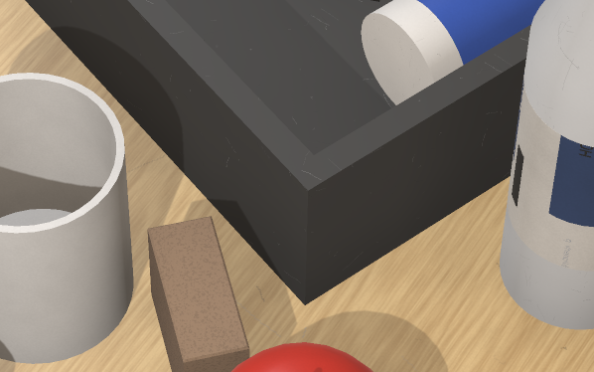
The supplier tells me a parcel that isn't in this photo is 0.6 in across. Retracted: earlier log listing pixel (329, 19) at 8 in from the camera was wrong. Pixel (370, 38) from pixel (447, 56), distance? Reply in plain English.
Around 1.6 in.
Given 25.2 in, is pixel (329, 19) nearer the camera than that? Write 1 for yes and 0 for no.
0
